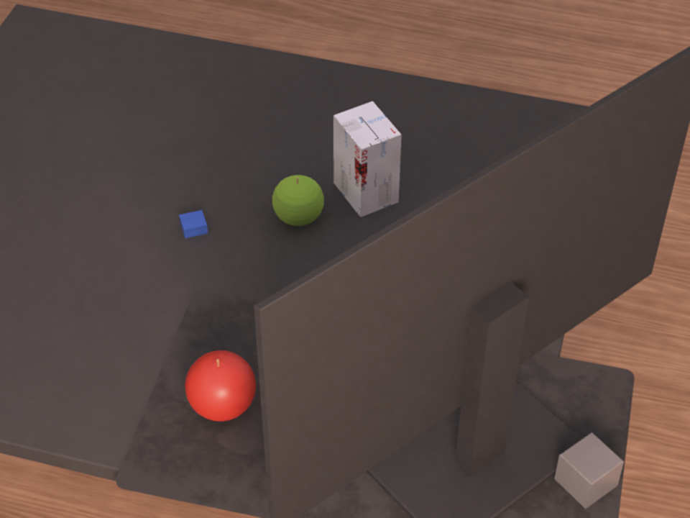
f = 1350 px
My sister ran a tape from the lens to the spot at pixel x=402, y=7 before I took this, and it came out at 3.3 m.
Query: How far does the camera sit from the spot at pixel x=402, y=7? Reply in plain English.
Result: The spot at pixel x=402, y=7 sits 3.3 m from the camera.
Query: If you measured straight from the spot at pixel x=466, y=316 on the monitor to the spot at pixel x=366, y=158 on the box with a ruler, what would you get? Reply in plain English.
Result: In the real scene, the spot at pixel x=466, y=316 on the monitor and the spot at pixel x=366, y=158 on the box are separated by 0.45 m, point to point.
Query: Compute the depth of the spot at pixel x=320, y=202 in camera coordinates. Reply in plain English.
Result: The distance from the camera to the spot at pixel x=320, y=202 is 1.79 m.
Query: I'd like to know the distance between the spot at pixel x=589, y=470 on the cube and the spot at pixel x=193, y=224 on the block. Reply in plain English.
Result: In the real scene, the spot at pixel x=589, y=470 on the cube and the spot at pixel x=193, y=224 on the block are separated by 0.63 m, point to point.
